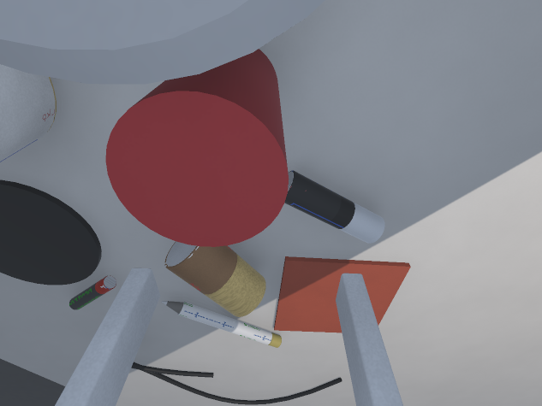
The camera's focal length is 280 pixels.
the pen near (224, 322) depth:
23.5 cm.
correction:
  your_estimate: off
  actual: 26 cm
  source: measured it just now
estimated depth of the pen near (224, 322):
26 cm.
